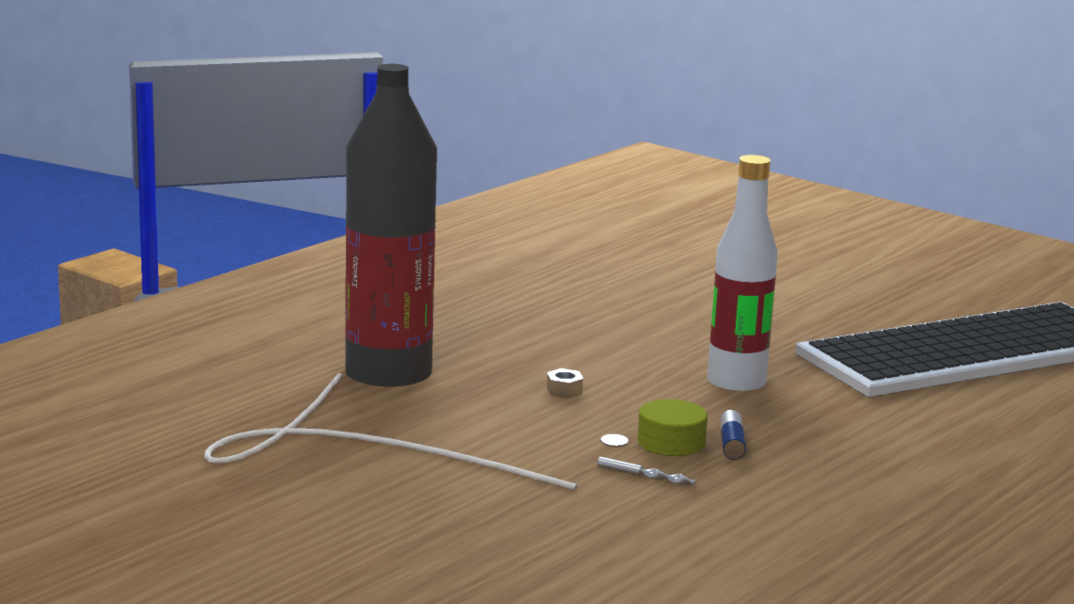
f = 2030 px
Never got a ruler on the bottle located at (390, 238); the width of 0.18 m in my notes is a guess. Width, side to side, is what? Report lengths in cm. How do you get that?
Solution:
Distance from the camera ≈ 196.6 cm
Endpoints: (345, 224), (434, 225)
Size in pixels = √((434 − 345)² + (225 − 224)²) = 89 px
Physical size = distance from the camera × size in pixels / focal length = 196.6 × 89 / 2030 = 8.6 cm
